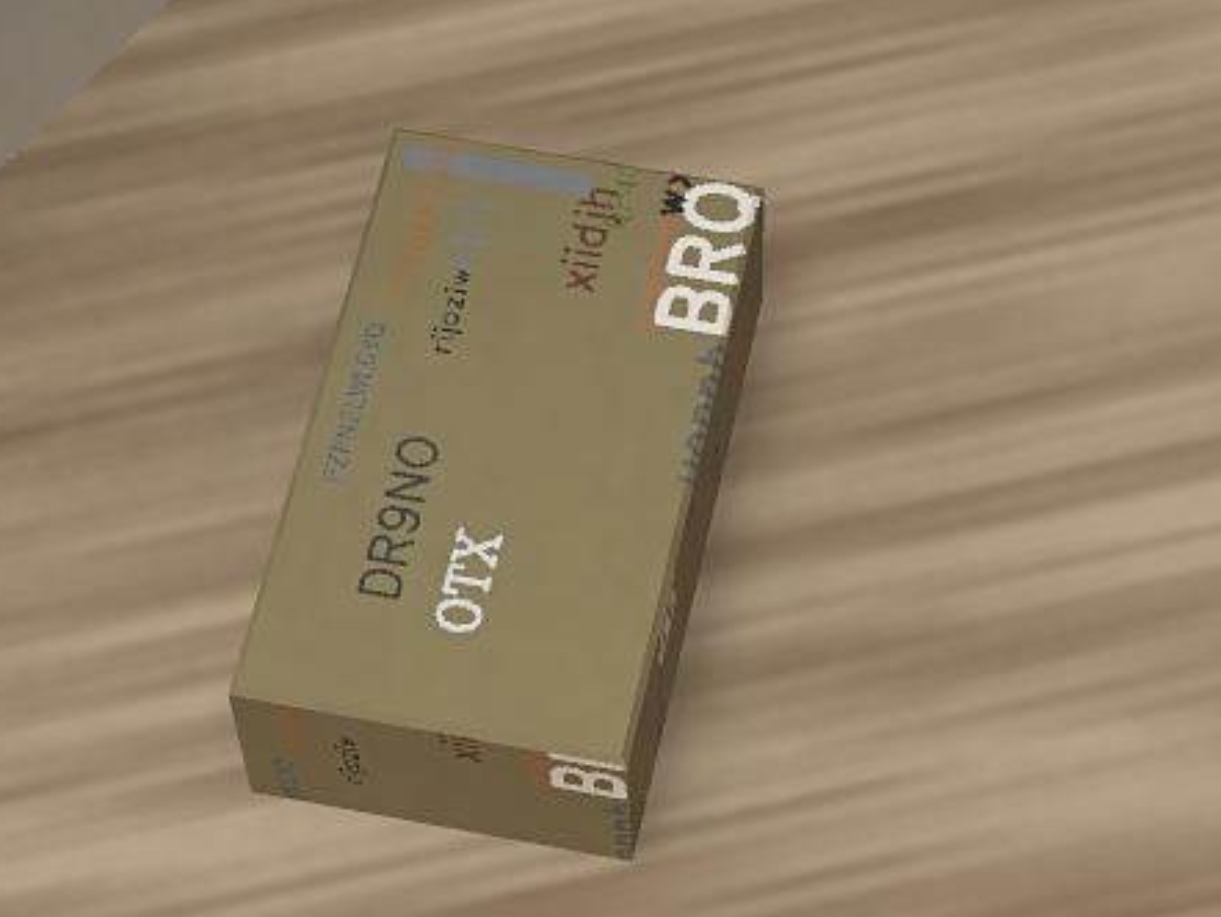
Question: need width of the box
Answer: 1.7 in

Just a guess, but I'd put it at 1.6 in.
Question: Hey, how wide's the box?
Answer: 1.7 in

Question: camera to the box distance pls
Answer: 16.5 in

